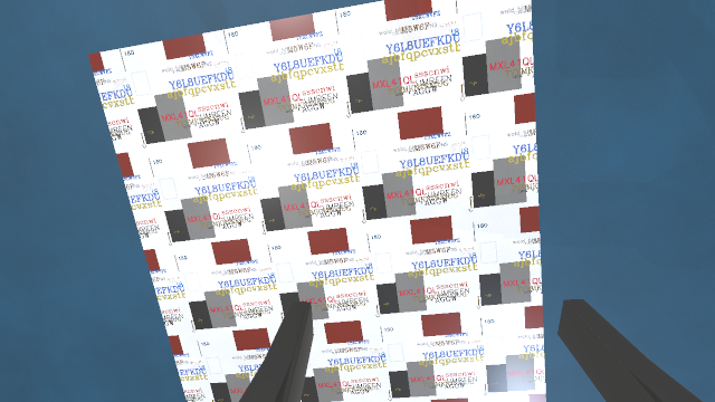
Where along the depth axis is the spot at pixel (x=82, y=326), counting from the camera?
Approx. 222 mm
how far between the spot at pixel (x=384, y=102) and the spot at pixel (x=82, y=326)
Approx. 220 mm
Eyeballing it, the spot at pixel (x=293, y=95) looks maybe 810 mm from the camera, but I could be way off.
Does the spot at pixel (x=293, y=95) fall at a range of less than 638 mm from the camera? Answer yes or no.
Yes
